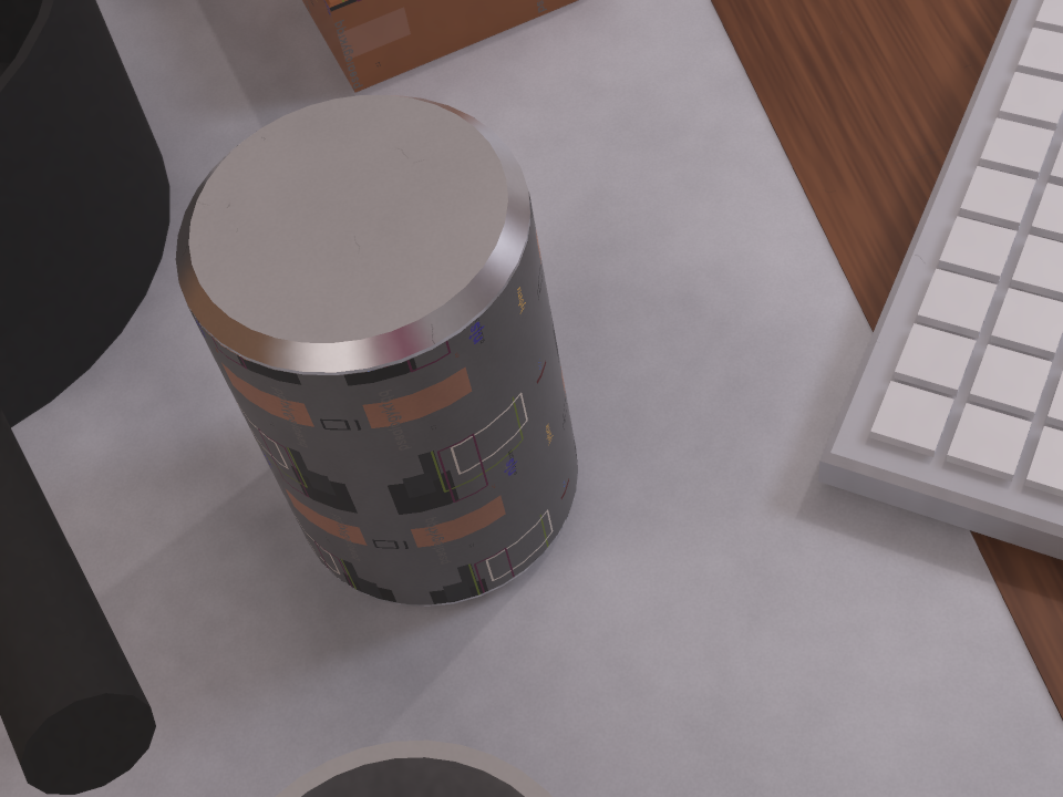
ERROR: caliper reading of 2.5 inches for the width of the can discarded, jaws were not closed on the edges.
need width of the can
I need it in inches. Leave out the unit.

2.8

